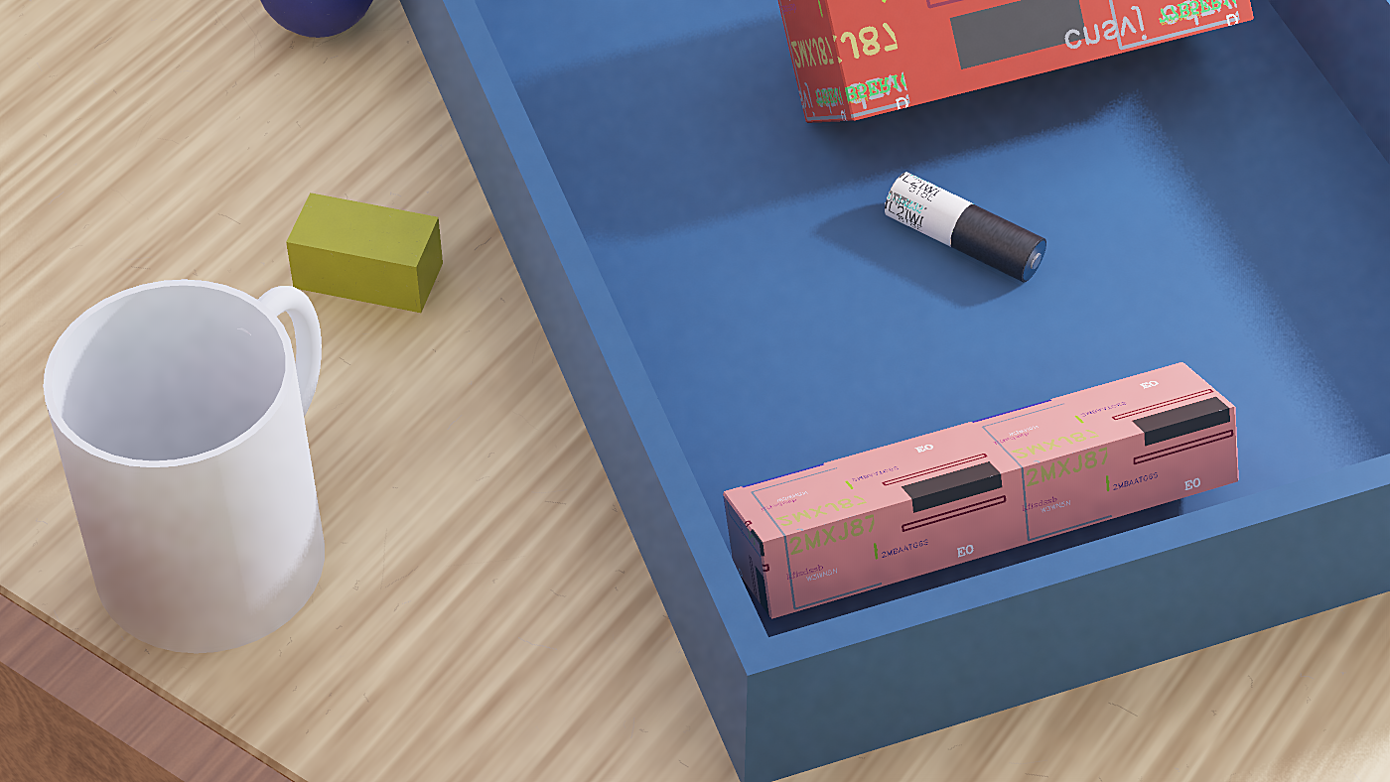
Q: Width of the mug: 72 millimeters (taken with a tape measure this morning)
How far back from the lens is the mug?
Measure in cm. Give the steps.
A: Real size ≈ 7.2 cm (given)
Edges: (64, 468), (311, 464)
Size in the image = √((311 - 64)² + (468 - 464)²) = 247 px
Focal length ≈ 2770 px
Distance from the camera = focal length · real size / size in the image = 2770 · 7.2 / 247 = 80.7 cm
